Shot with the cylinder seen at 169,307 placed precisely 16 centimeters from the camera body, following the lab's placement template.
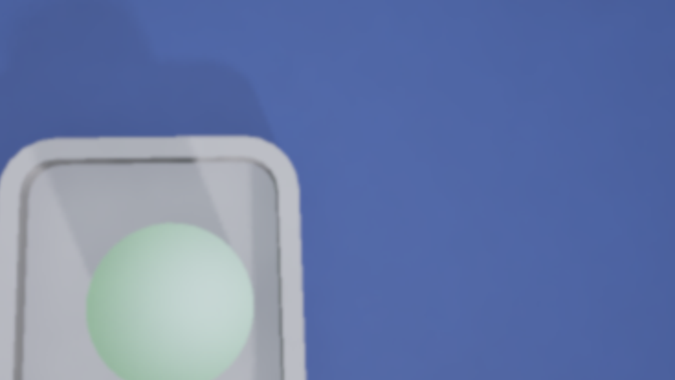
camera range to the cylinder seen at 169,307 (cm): 16
